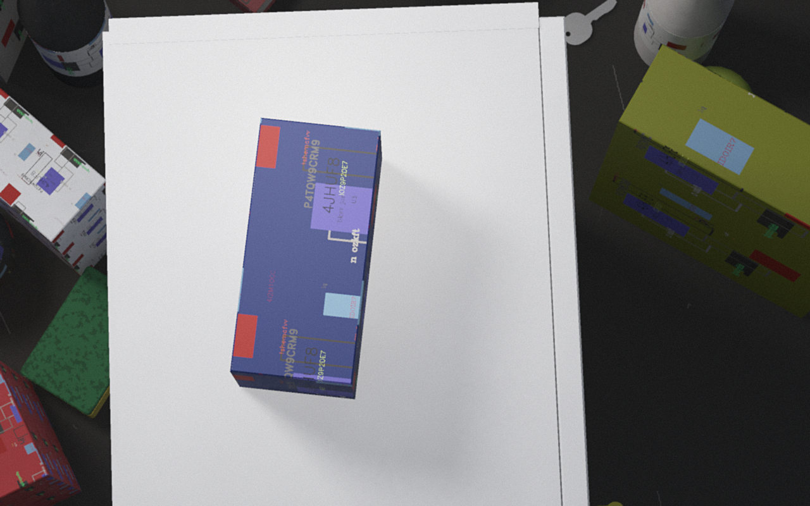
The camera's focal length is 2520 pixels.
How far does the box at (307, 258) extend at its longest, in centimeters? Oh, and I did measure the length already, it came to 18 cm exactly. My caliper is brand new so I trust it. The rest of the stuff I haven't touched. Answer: 18 cm
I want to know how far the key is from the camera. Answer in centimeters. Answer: 244 cm
